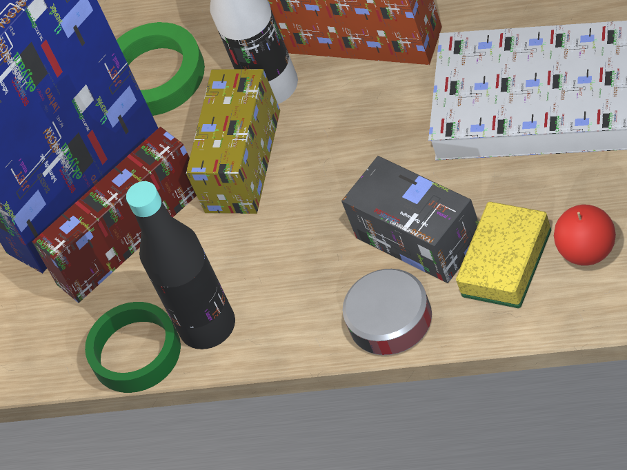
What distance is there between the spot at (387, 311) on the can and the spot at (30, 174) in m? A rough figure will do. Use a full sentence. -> The distance from the spot at (387, 311) on the can to the spot at (30, 174) is 0.4 m.
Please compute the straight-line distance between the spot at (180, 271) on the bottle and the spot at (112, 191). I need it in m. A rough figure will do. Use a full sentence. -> Taking depth into account, the spot at (180, 271) on the bottle and the spot at (112, 191) are 0.2 m apart.
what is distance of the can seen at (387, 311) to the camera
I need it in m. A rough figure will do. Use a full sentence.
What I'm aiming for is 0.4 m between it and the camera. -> The distance between the lens and the can seen at (387, 311) is 2.6 m.
